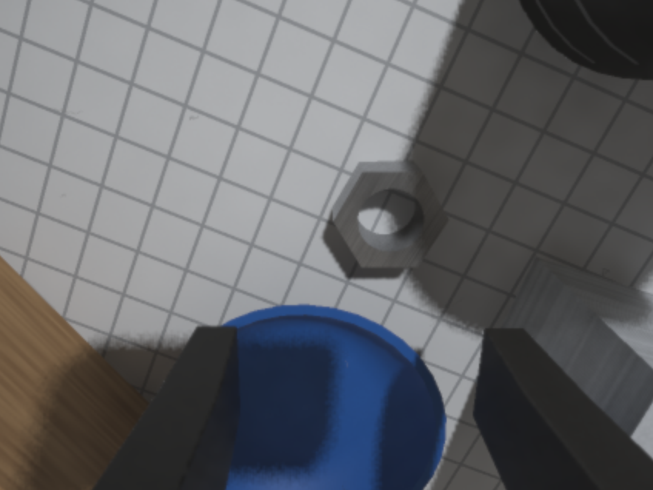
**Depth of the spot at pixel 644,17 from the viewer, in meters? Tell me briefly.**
Looks like 0.081 metres.

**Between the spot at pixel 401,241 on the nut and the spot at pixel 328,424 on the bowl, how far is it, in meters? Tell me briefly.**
Approximately 0.066 metres.

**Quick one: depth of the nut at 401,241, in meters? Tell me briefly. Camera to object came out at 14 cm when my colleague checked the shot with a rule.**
0.14 metres, as you mentioned.

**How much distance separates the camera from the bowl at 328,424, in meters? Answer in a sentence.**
That's 0.167 metres.

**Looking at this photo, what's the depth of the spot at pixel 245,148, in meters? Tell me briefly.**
Depth: 0.139 metres.

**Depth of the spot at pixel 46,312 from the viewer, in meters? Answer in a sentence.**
That's 0.153 metres.

